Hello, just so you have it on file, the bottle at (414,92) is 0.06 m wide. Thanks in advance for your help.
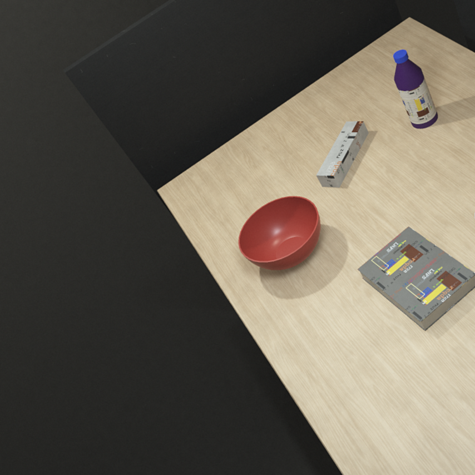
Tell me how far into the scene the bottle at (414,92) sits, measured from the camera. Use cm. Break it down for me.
Real span = 6.0 cm (given)
Edges: (399, 94), (426, 83)
Apparent span = √((426 − 399)² + (94 − 83)²) = 29 px
Focal length ≈ 780 px
Depth = focal length × real span / apparent span = 780 × 6.0 / 29 = 161.4 cm
